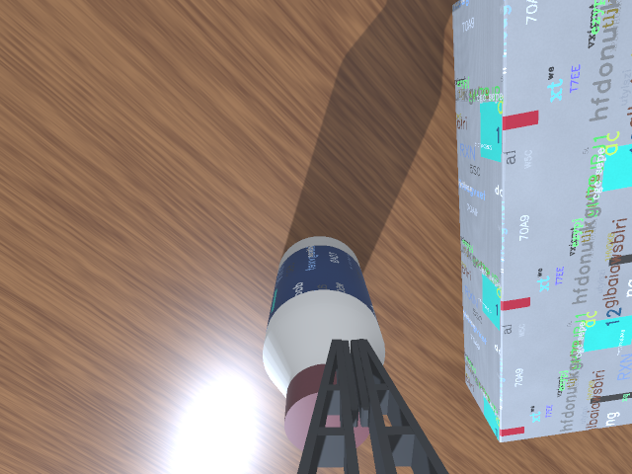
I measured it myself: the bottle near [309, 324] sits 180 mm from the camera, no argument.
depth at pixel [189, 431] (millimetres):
359
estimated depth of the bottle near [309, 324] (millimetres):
180
